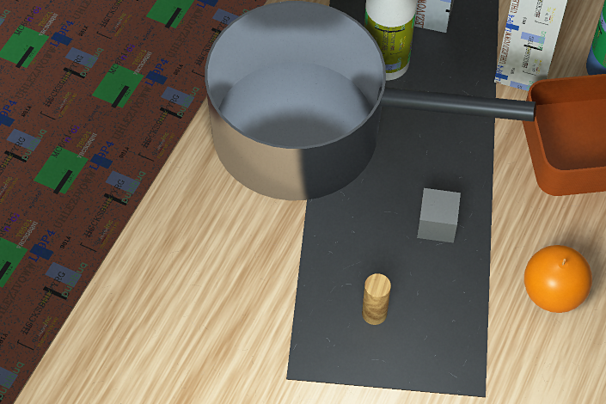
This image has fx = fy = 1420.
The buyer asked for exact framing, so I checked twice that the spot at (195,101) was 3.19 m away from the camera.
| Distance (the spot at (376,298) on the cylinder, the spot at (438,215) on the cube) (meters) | 0.18 |
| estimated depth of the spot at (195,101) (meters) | 3.19 |
